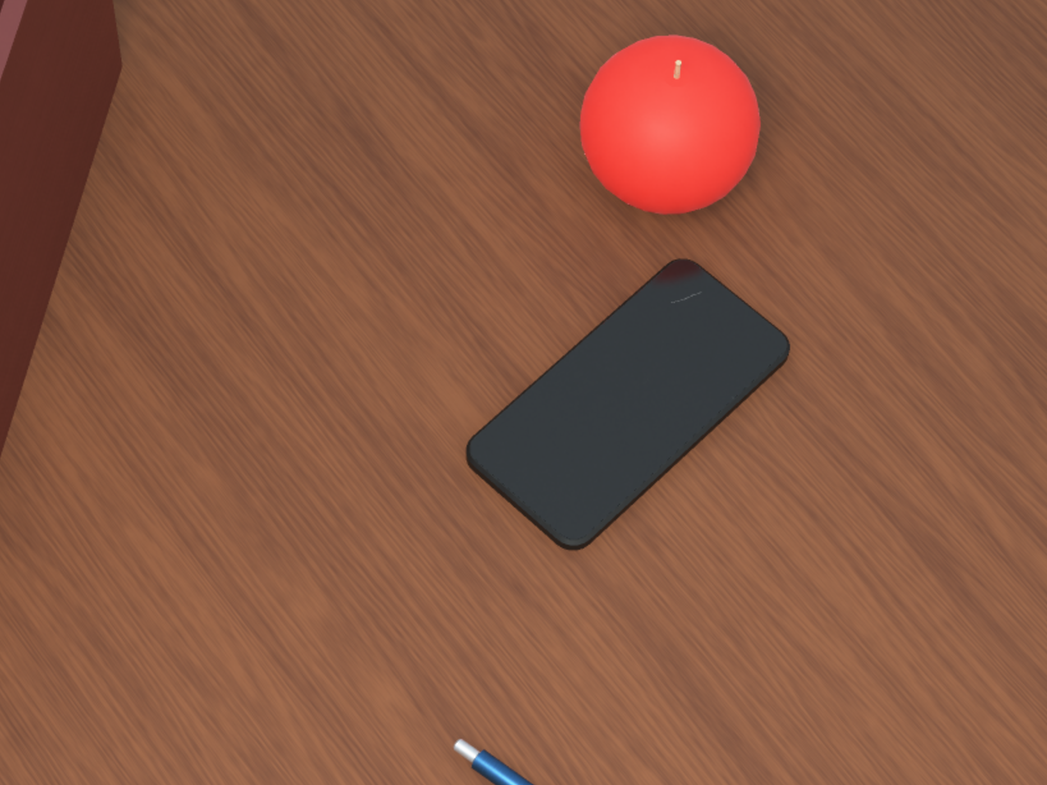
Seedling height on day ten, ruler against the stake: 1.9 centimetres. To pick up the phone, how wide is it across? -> 6.9 centimetres
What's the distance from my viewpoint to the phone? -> 120.8 centimetres
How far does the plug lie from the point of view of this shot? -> 112.1 centimetres
